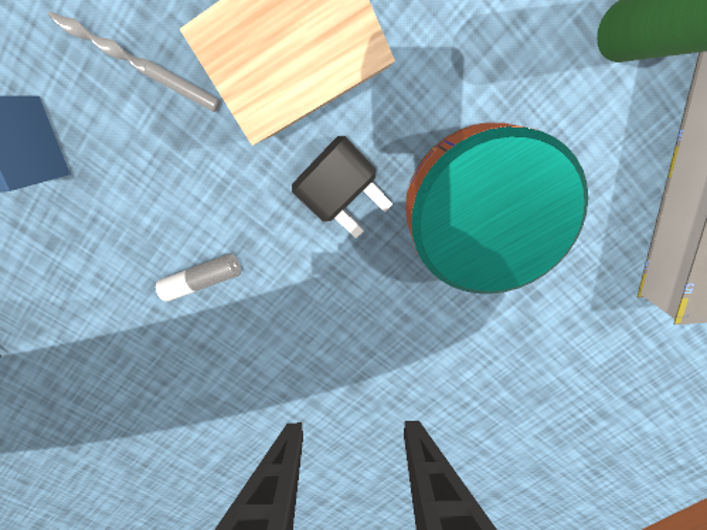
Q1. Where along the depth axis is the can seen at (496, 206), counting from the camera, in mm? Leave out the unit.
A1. 173

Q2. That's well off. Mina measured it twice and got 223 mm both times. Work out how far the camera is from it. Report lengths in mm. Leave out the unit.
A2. 223

